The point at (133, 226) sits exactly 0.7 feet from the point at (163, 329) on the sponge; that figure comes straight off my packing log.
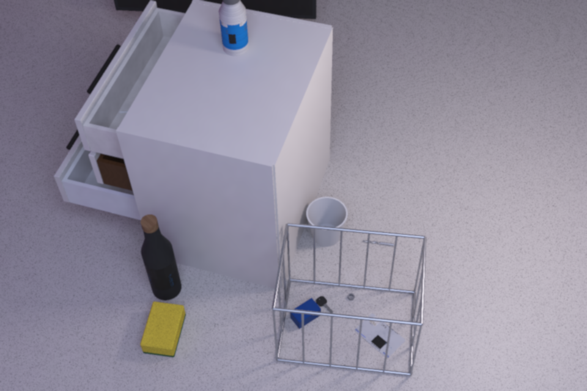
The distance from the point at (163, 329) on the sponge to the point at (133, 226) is 0.7 feet.
